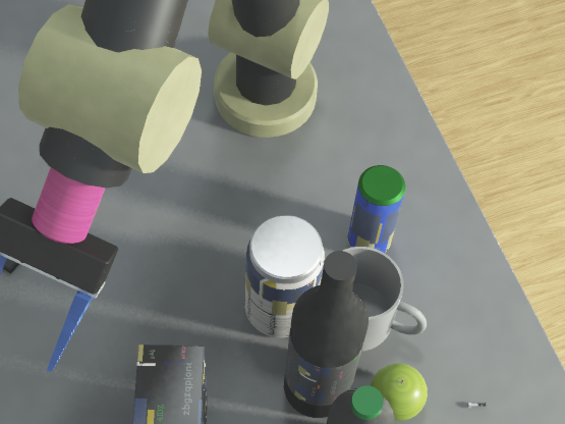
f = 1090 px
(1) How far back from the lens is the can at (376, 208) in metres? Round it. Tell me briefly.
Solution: Approximately 1.22 m.
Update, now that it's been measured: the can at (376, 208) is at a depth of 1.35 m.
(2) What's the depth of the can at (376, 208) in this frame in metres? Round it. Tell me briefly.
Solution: 1.35 m.
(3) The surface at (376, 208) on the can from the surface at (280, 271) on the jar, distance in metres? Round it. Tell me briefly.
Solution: I get 0.16 m.
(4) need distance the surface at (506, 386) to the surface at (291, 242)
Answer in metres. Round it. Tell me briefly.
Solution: It comes to 0.35 m.
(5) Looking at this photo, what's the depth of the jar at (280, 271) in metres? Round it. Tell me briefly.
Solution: 1.26 m.
